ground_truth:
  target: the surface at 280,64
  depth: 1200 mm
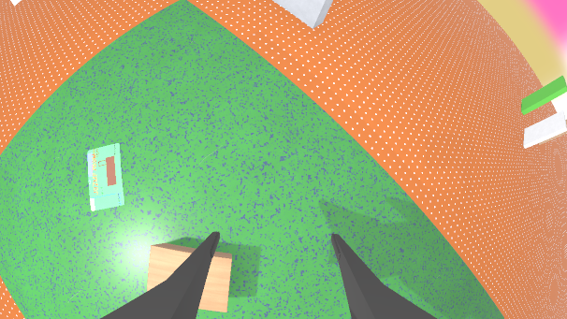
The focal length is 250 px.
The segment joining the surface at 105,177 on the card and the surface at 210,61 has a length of 236 mm.
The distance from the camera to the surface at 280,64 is 1200 mm.
